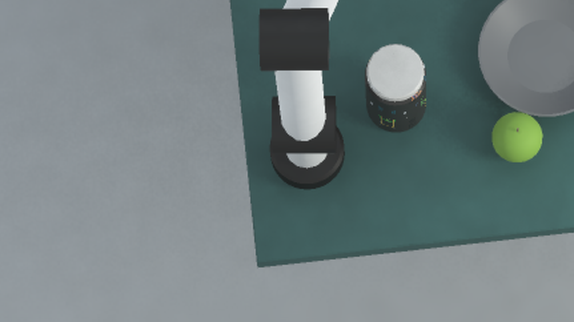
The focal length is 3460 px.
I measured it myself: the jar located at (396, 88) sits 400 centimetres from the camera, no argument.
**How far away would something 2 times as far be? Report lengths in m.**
8 m

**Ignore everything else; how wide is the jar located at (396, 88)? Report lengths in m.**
0.07 m

